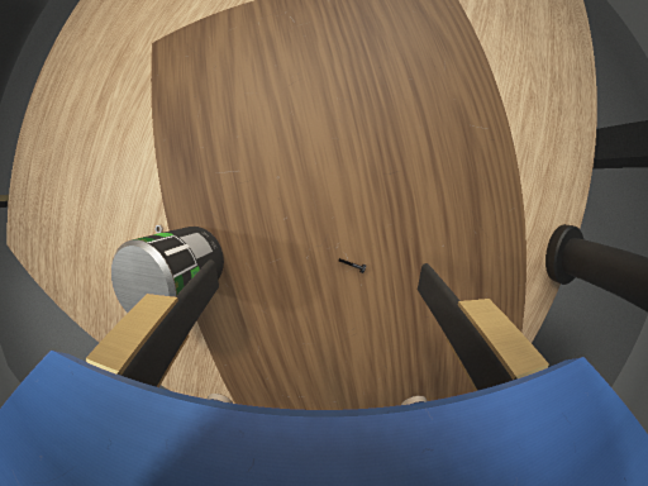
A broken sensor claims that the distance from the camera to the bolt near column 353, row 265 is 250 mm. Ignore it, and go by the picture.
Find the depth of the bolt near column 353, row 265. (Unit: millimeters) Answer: Around 265 millimetres.
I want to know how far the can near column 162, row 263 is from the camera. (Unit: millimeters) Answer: About 162 millimetres from the camera.
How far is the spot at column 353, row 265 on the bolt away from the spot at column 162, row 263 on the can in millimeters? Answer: Looks like 182 millimetres.
